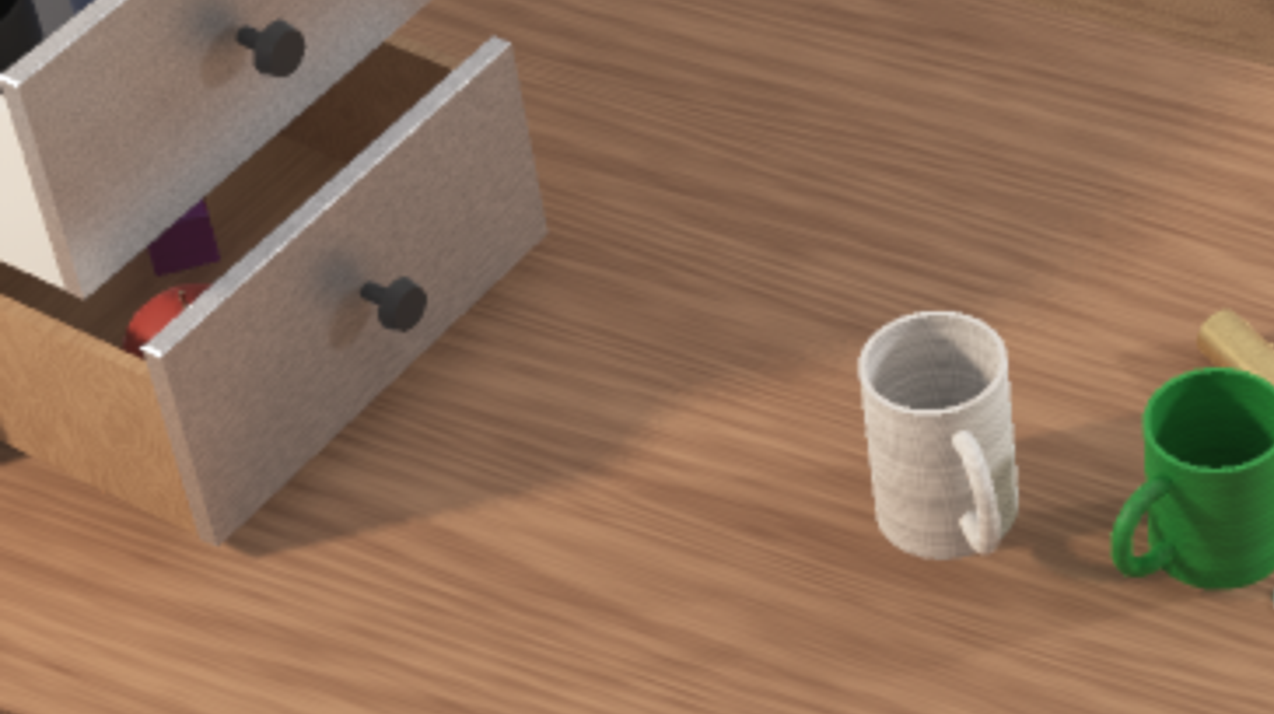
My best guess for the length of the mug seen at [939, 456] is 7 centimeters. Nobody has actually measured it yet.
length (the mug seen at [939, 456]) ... 12 centimeters
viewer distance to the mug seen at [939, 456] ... 177 centimeters
